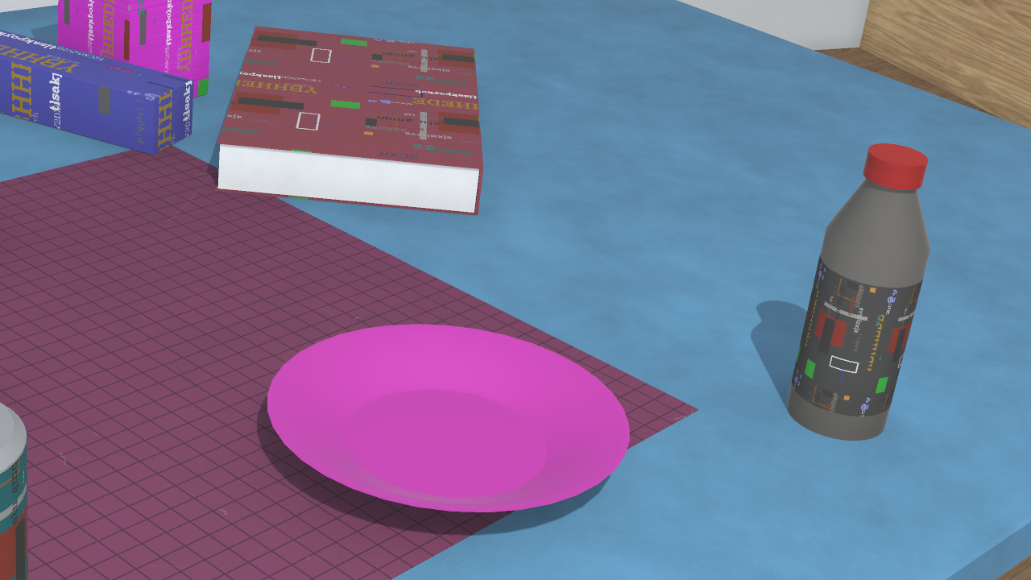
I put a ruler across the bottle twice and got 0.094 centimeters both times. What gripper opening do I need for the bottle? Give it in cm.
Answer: That 0.094 centimeters doesn't fit this picture. I'd estimate 5.3 centimeters.
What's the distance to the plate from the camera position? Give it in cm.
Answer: Approximately 82.2 centimeters.
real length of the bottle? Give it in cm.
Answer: Roughly 15.7 centimeters.
